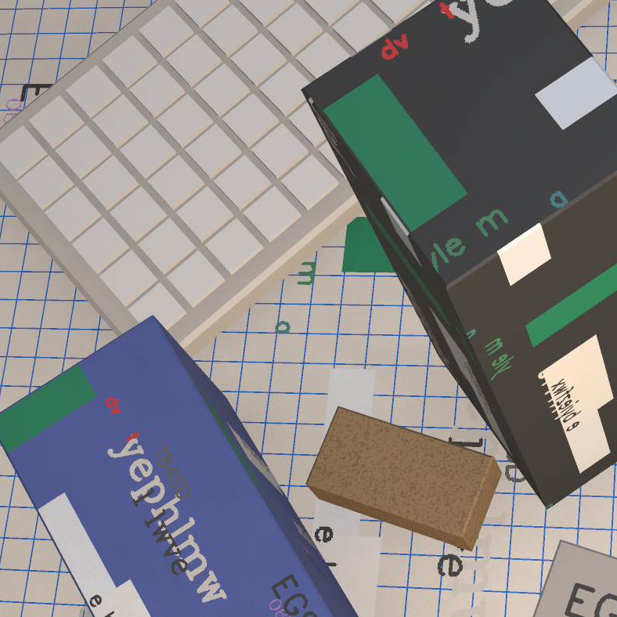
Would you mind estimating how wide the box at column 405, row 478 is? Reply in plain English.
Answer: In reality, the box at column 405, row 478 is 33 mm wide.
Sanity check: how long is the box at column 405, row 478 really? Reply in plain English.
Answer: The span of the box at column 405, row 478 along its longest direction is 64 mm.
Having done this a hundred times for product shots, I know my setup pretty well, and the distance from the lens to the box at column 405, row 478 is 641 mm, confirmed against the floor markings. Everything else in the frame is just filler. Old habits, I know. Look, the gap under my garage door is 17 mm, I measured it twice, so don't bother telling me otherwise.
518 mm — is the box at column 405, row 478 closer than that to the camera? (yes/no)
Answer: No.
